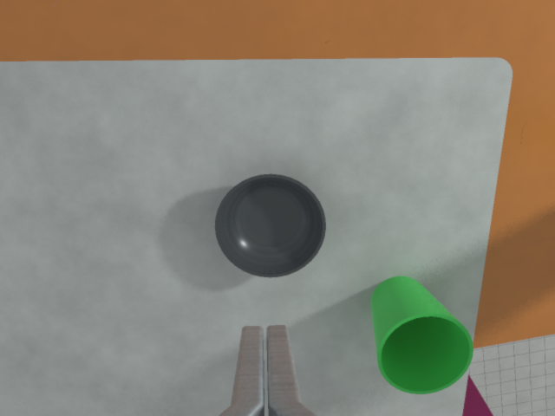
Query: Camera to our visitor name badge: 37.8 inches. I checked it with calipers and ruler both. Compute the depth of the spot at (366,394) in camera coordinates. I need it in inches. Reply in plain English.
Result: Around 20.1 inches.
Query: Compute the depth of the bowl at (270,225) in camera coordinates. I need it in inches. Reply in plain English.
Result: Estimated at 17.4 inches.
